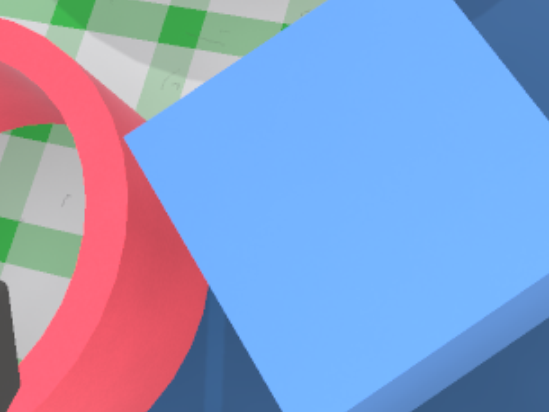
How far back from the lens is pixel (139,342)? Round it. 19 cm.
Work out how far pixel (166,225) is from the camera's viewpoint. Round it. Approximately 19 cm.
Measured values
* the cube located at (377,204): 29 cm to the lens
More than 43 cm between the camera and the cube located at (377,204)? no
